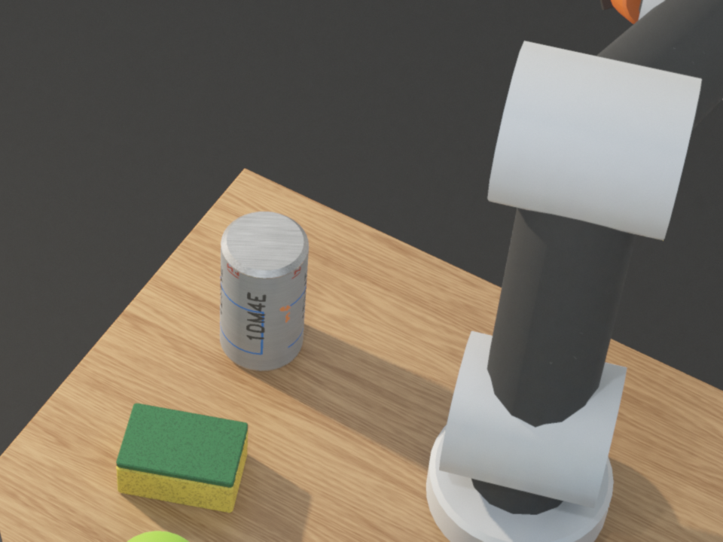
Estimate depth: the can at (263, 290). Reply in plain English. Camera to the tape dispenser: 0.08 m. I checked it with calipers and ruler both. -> The depth is 1.52 m.
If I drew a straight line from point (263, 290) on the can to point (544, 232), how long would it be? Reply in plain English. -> Roughly 0.29 m.
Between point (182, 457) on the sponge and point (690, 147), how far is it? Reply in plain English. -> Just about 1.53 m.
